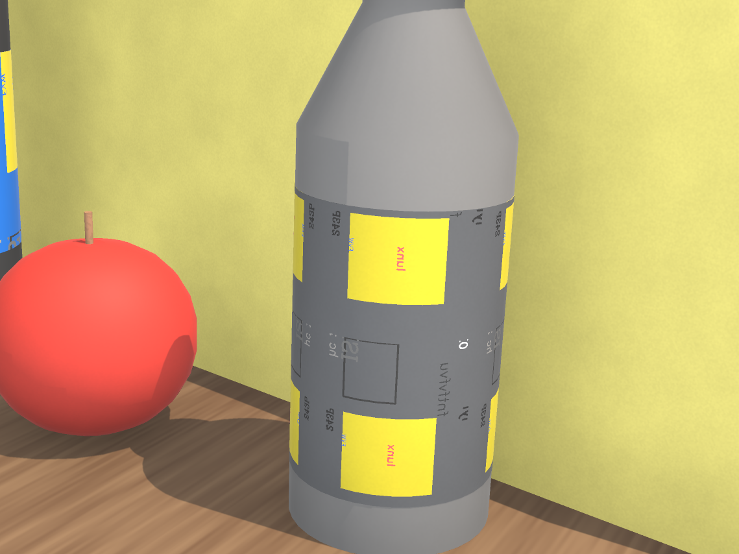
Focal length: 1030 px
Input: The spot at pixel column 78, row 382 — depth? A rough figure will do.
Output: 31 cm.
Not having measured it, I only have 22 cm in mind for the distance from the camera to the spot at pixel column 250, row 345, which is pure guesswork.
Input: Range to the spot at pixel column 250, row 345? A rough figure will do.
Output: 38 cm.
